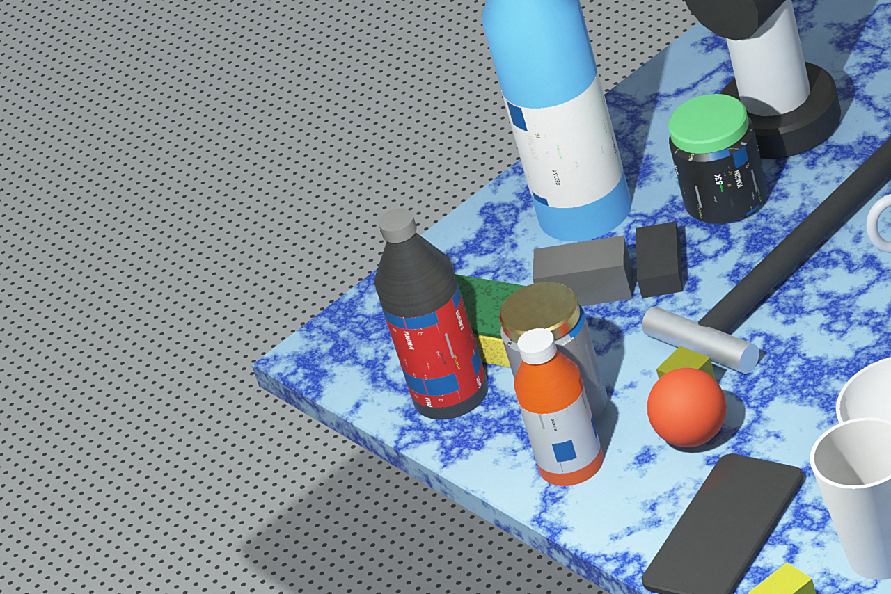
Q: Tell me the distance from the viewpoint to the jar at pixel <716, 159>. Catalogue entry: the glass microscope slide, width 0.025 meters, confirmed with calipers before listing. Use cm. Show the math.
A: Physical size ≈ 7.6 cm
Edge pixels: (675, 169), (758, 148)
Size in the image = √((758 − 675)² + (169 − 148)²) = 86 px
Focal length ≈ 3450 px
Depth = focal length × physical size ÷ size in the image = 3450 × 7.6 ÷ 86 = 304.9 cm
